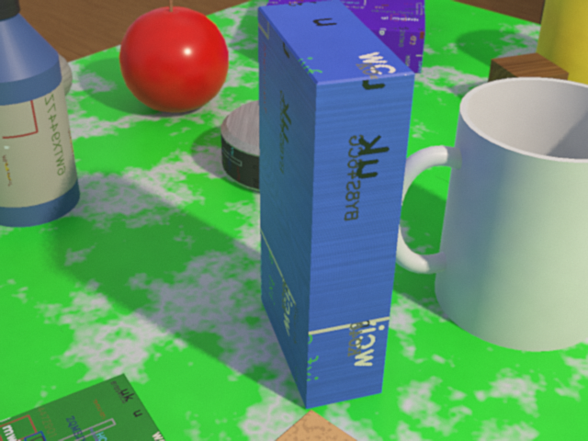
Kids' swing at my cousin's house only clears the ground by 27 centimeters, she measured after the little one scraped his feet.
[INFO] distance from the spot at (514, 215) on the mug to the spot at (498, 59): 28.6 centimeters
